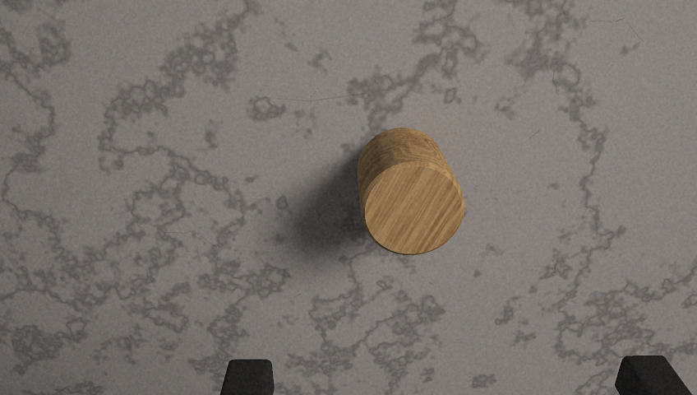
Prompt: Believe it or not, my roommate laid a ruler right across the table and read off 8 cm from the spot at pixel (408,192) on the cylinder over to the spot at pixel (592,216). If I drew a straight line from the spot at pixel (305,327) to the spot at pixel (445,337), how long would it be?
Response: 5.4 cm

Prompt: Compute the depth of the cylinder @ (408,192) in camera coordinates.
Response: 14.5 cm

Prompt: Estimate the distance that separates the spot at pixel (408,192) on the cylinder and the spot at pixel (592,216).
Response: 8 cm

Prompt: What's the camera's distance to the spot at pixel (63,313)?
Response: 19.8 cm

